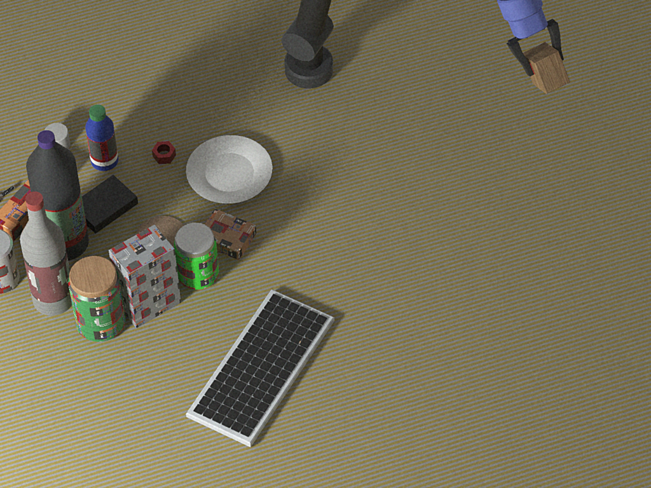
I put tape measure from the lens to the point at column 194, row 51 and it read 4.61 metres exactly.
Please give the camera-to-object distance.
4.61 metres, going by the figure you gave.
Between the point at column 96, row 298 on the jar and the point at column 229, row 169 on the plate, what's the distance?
It comes to 0.46 metres.
